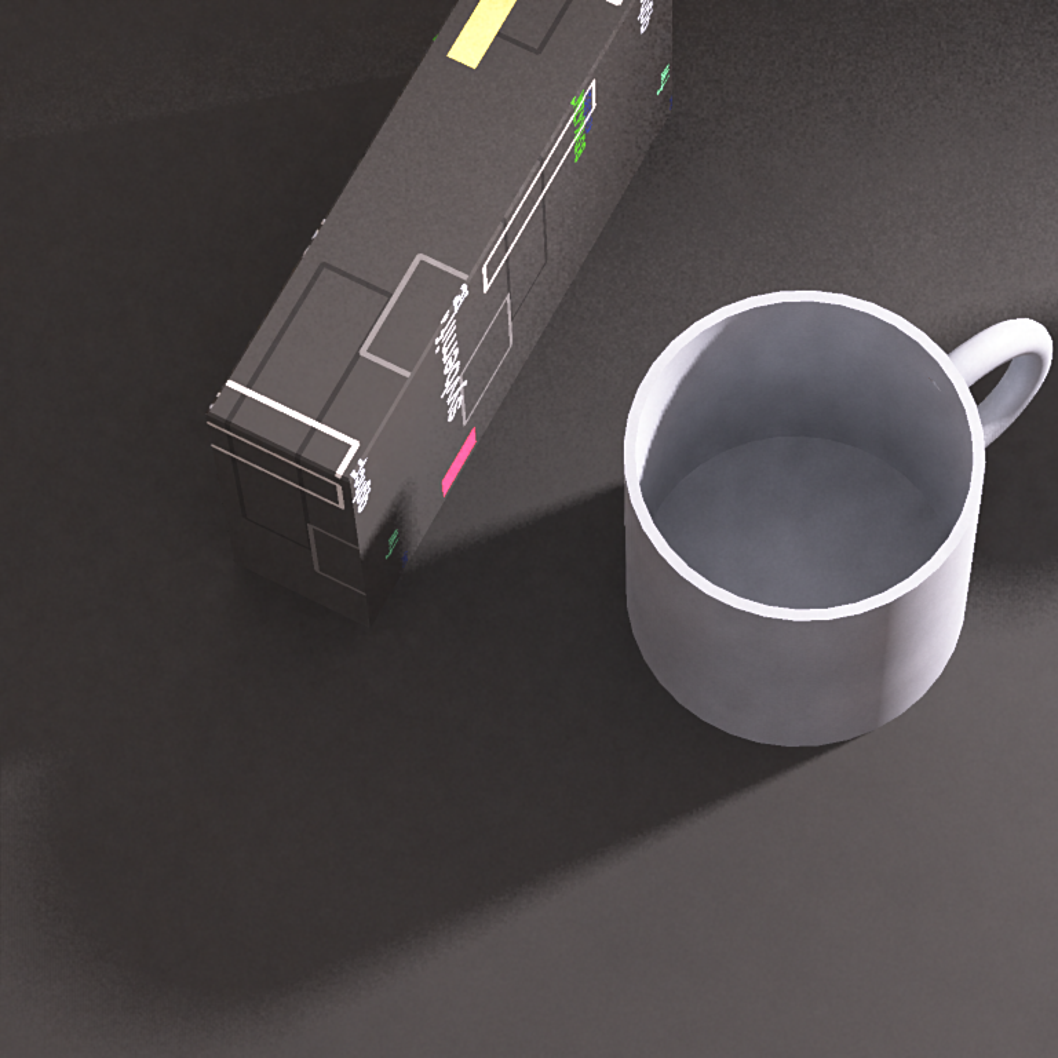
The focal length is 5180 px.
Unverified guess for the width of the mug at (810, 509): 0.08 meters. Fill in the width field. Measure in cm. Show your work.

Depth: about 132.1 cm
Edge pixels: (624, 440), (971, 557)
Size in pixels = sqrt((971 - 624)^2 + (557 - 440)^2) = 366 px
Real size = depth * size in pixels / focal length = 132.1 * 366 / 5180 = 9.3 cm
